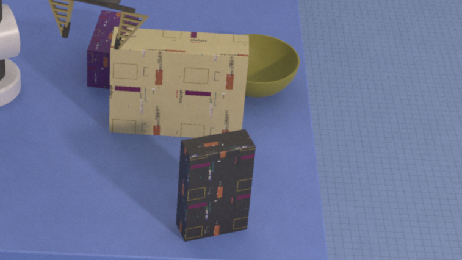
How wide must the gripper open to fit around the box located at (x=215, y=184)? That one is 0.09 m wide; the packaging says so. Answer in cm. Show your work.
Actual size = 9.0 cm (given)
No estimate is needed, so the answer is 9.0 cm.
